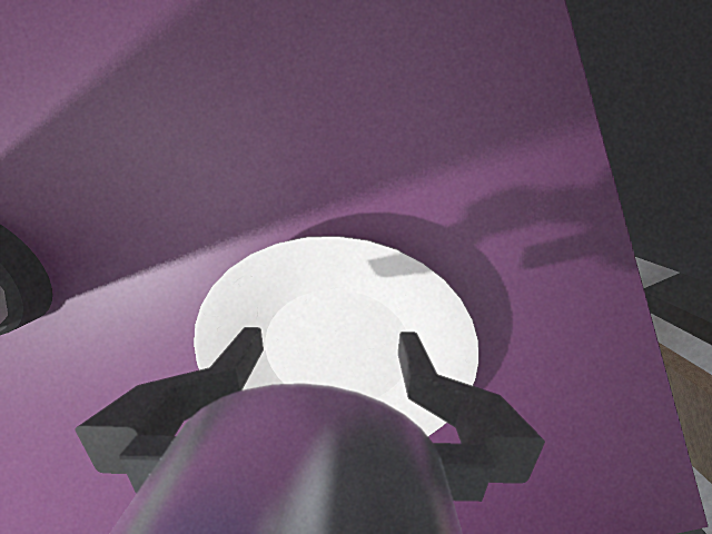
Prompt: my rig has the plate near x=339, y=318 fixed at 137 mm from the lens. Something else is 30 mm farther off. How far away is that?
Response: Going by the figure you gave, it's 167 mm.

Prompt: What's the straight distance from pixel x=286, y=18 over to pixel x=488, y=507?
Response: It comes to 349 mm.

